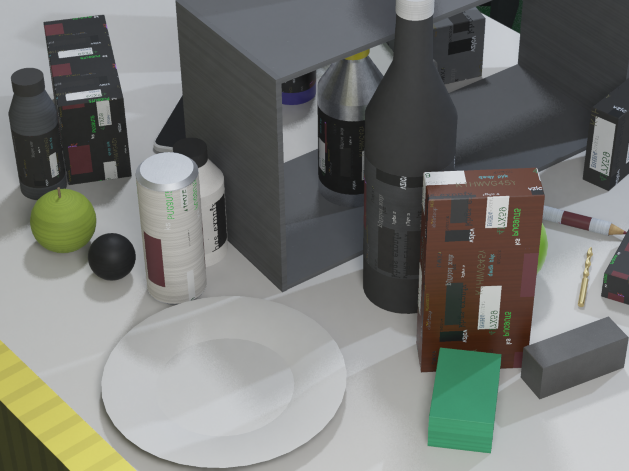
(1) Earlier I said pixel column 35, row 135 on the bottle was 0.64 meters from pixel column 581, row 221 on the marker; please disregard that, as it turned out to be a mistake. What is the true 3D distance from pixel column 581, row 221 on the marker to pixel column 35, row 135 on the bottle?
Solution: Just about 0.51 meters.
